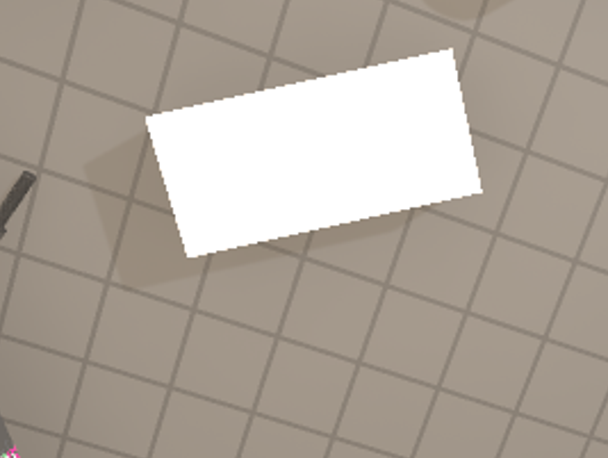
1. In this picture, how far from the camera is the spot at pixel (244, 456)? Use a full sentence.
The spot at pixel (244, 456) has a depth from the camera of 25.2 cm.
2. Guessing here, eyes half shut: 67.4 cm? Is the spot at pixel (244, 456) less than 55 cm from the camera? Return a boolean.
true
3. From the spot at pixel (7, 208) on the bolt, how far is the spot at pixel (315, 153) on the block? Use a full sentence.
In the real scene, the spot at pixel (7, 208) on the bolt and the spot at pixel (315, 153) on the block are separated by 9.1 cm, point to point.
